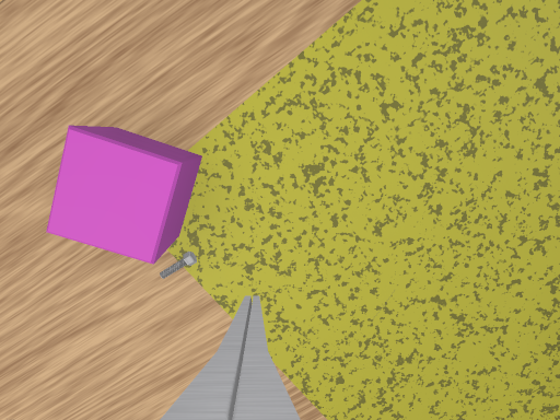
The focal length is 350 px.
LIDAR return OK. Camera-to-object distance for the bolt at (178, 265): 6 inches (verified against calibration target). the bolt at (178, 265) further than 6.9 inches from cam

no

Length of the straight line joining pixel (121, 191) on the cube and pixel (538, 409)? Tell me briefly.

I get 8.6 inches.

